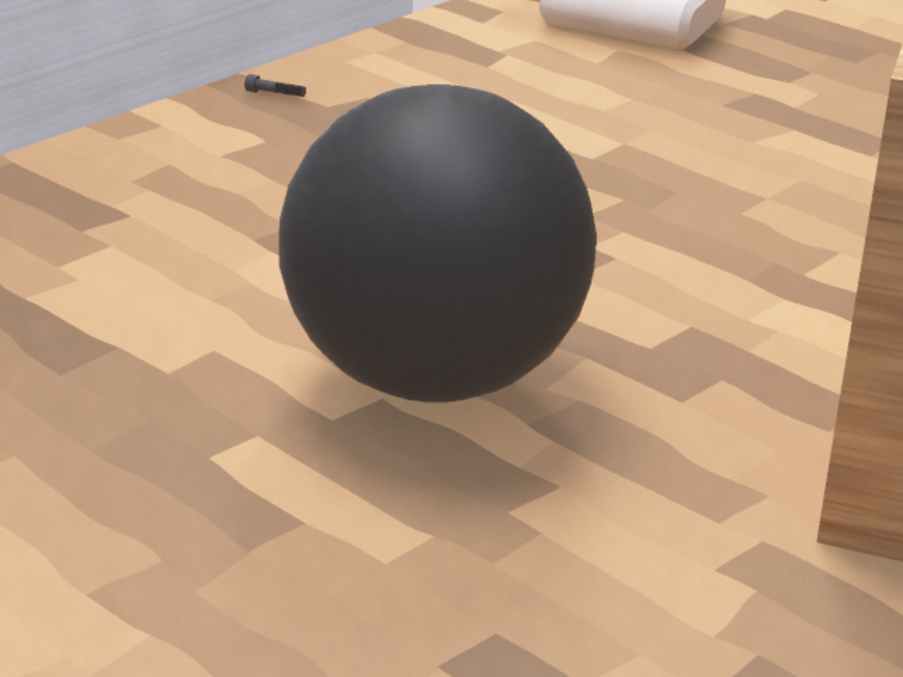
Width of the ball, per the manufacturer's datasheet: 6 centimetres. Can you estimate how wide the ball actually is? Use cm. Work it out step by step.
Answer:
Actual span = 6.0 cm (your figure)
There's nothing to calculate: the width is 6.0 cm.
